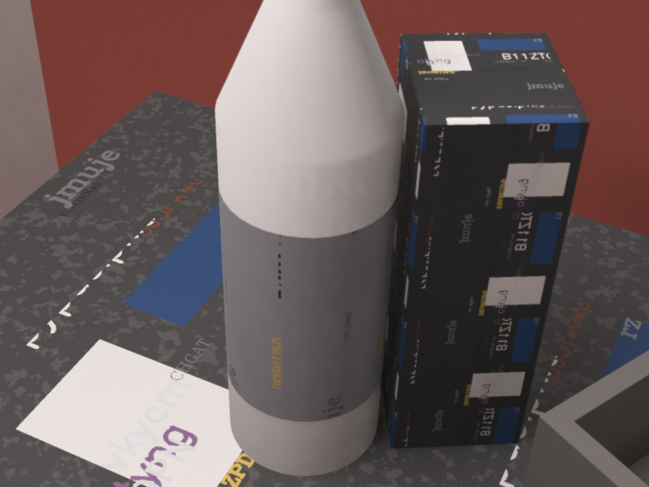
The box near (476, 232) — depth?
17.1 inches.

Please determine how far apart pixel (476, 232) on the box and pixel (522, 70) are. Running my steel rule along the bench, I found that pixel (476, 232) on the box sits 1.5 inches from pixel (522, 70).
1.5 inches.

